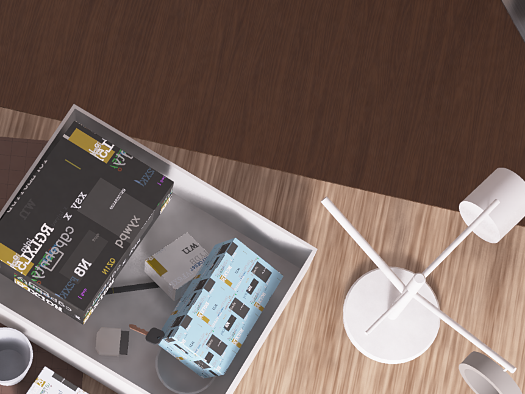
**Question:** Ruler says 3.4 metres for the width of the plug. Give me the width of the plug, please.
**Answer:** It looks closer to 0.04 metres, so I'd double-check that 3.4 metres.

